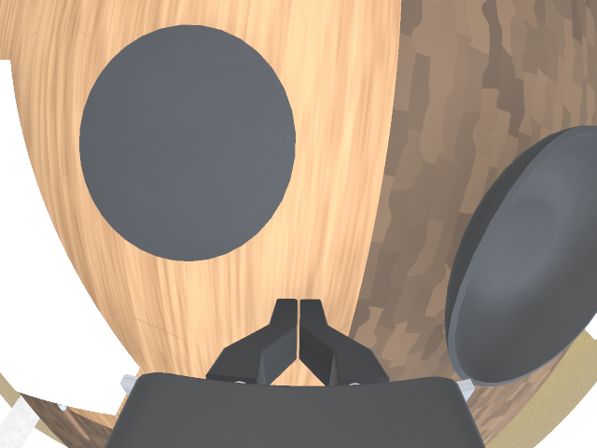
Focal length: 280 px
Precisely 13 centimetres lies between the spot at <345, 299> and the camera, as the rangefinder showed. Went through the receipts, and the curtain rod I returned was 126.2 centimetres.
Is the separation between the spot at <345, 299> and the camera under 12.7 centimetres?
nope
